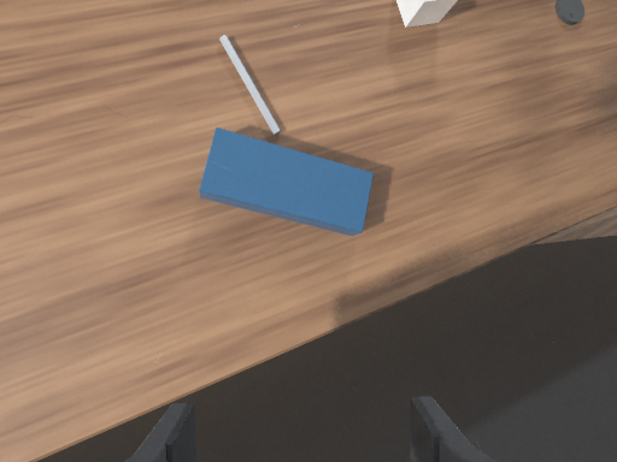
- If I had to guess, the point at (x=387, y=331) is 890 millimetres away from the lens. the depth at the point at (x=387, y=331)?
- 674 millimetres
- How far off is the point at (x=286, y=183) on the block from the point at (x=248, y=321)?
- 82 millimetres
